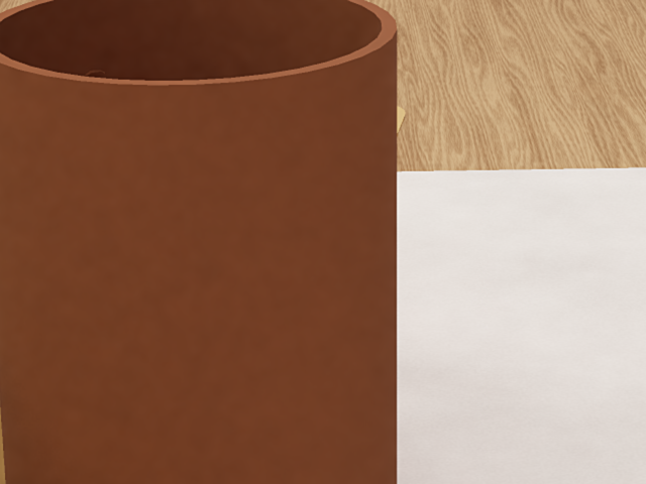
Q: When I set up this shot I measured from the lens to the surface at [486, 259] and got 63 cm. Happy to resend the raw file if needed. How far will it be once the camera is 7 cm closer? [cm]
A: It works out to 56 cm.
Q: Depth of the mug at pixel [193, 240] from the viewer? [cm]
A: 40.6 cm from the camera.
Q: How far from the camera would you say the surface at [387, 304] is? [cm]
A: Depth: 44.2 cm.
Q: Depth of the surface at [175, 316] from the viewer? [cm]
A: 41.2 cm.
